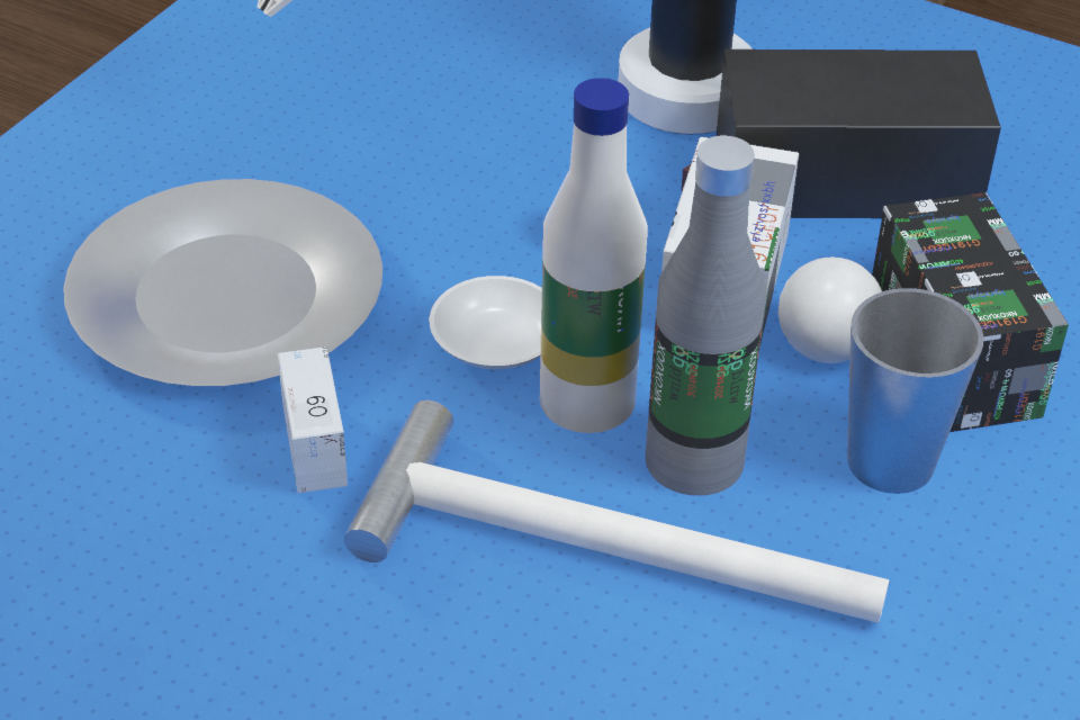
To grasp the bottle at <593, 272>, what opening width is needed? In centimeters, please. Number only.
6
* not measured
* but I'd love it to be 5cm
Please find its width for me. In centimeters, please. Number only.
6
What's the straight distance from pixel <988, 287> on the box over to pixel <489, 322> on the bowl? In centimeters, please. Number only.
31
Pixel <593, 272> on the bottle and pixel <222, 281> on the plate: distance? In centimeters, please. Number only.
30
